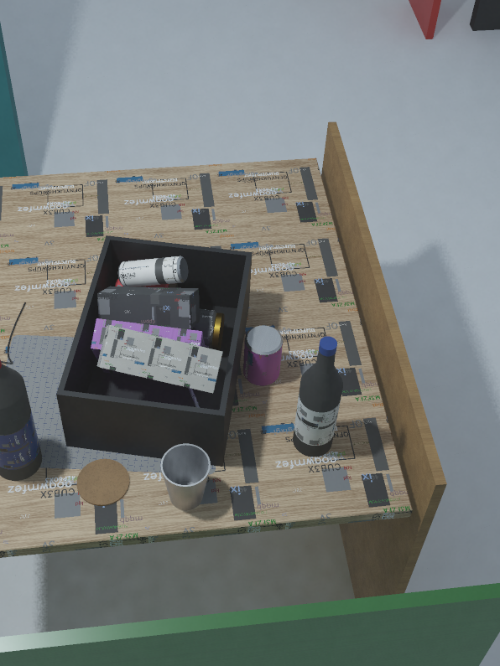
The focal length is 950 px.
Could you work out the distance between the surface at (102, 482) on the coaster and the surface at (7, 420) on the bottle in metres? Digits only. 0.24
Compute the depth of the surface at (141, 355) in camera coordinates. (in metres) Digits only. 1.66
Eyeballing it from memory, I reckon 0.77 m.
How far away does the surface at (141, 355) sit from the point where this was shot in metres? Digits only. 1.66
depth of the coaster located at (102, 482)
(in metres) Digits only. 1.76
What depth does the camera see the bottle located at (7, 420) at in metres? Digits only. 1.6
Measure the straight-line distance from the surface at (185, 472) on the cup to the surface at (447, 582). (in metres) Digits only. 1.04
